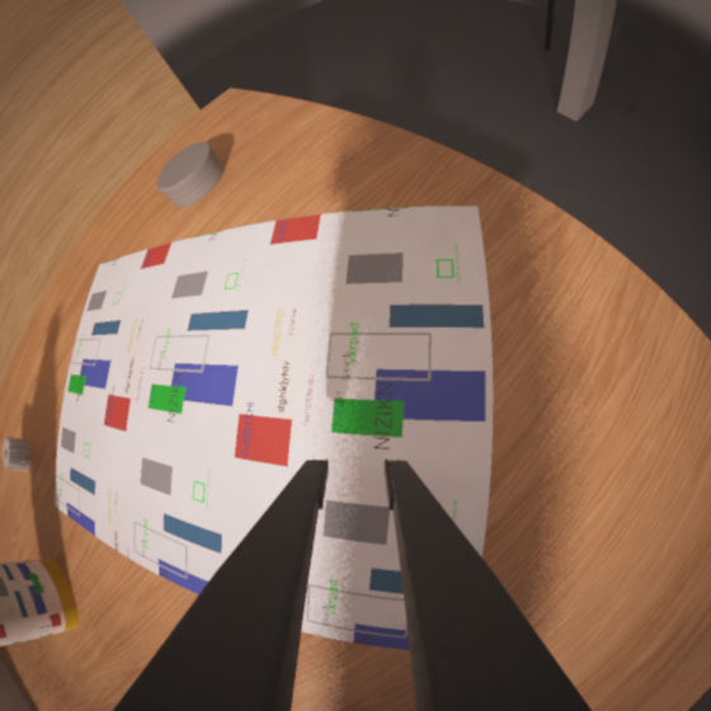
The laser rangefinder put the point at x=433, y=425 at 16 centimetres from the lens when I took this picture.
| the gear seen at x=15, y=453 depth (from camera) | 22 centimetres |
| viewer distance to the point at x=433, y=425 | 16 centimetres |
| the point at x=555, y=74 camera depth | 167 centimetres |
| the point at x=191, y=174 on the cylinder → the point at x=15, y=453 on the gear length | 38 centimetres |
